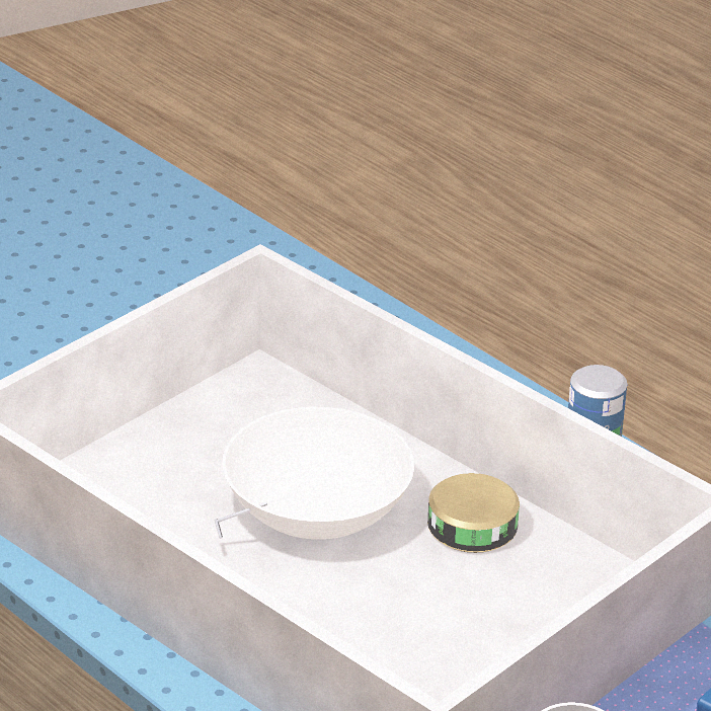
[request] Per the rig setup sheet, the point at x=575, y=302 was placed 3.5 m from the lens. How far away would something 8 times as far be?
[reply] 28 m
